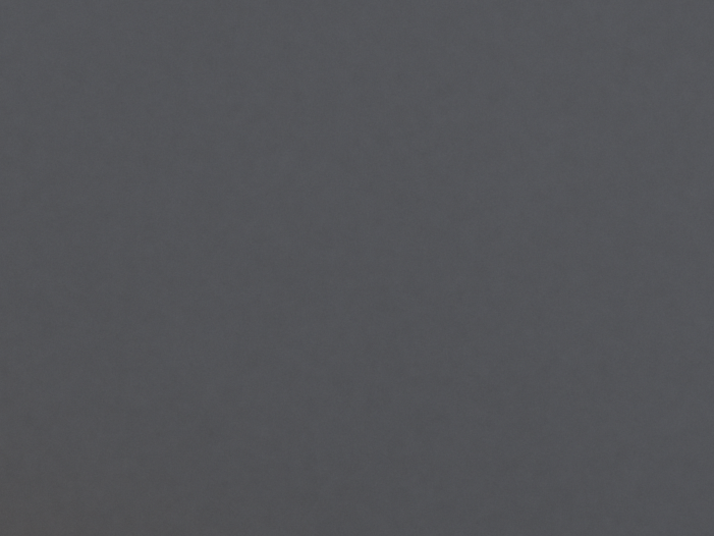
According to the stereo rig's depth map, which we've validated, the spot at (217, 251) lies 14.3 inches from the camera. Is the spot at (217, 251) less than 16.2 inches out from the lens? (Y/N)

Y

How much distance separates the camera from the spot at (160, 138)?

14.1 inches

